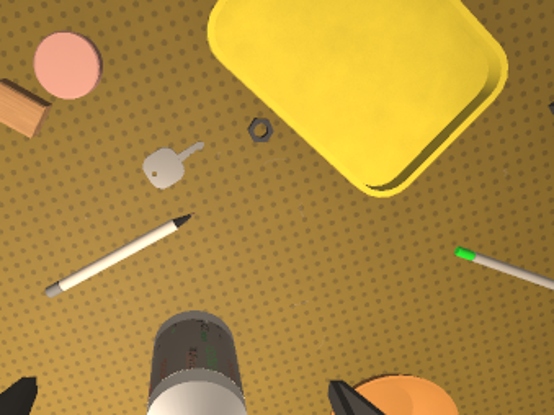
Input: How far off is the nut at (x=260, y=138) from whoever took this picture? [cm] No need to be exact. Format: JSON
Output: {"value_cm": 39}
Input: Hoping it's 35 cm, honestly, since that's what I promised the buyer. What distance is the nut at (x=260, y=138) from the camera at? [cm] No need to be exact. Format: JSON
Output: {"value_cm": 39}
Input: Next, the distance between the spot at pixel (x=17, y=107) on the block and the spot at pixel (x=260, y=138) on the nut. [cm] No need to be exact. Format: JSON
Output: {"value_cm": 17}
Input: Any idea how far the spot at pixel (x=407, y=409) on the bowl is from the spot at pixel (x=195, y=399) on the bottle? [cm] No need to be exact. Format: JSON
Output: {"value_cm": 23}
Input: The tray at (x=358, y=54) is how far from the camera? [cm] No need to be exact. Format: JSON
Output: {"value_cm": 39}
